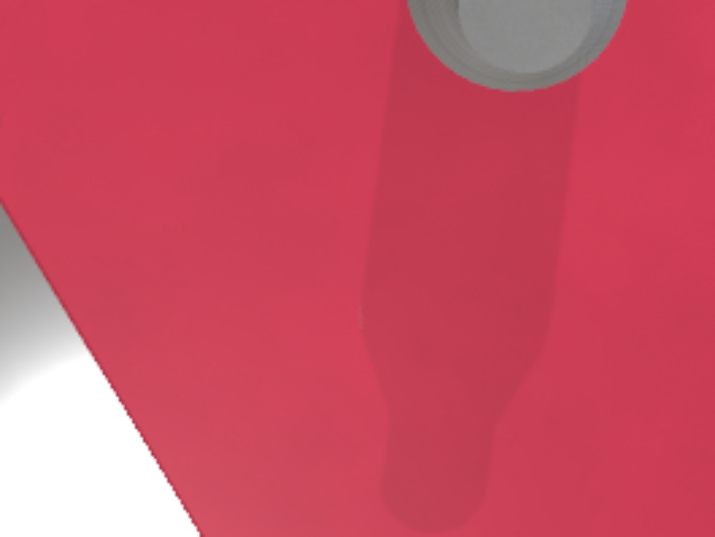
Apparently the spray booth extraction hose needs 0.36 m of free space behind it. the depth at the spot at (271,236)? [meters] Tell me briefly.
Estimated at 0.486 m.
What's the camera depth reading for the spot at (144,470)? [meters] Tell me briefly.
Looks like 1.24 m.
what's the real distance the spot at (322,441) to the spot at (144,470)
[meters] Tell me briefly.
approx 0.754 m
